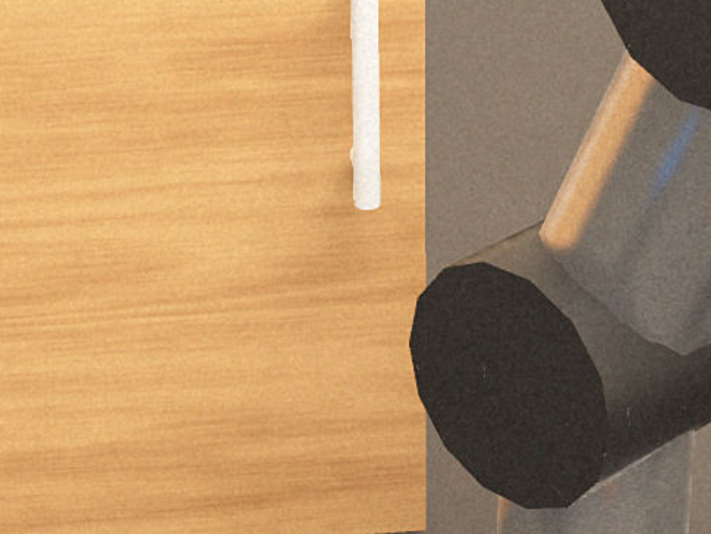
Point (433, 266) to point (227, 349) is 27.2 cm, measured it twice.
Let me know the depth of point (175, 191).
82 cm.
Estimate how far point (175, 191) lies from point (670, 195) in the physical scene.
22.6 cm.
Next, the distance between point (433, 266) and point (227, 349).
27.2 cm.
